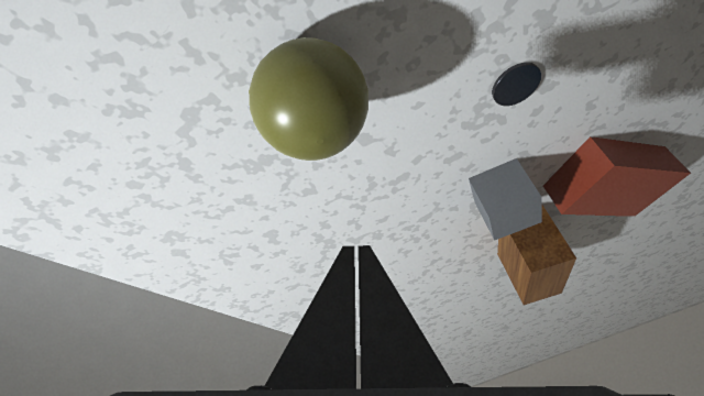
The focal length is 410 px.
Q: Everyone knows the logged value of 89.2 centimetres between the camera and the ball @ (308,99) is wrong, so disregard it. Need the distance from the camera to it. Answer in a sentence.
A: That's 12 centimetres.
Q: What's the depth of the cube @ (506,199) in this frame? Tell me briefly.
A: Looks like 21.4 centimetres.
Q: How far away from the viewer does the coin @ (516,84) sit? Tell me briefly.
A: Roughly 17.9 centimetres.
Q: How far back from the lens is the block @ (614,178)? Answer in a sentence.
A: The block @ (614,178) sits about 22.1 centimetres away.
